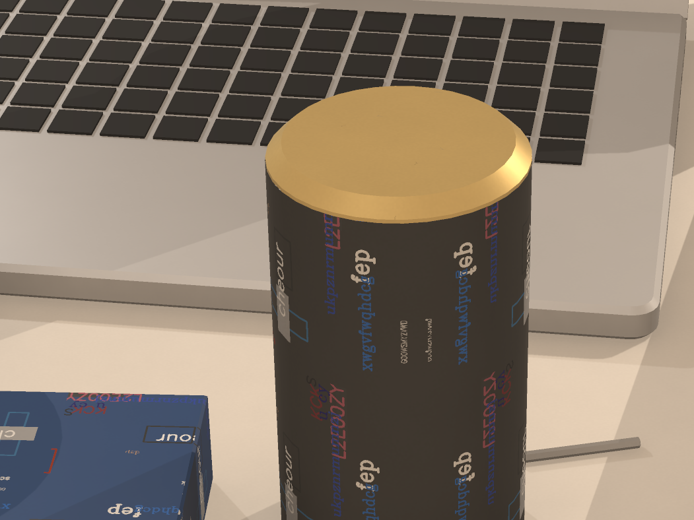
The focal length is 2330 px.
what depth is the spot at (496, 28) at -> 87.9 cm.
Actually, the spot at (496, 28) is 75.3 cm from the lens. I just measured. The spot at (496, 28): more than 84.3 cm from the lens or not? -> No.
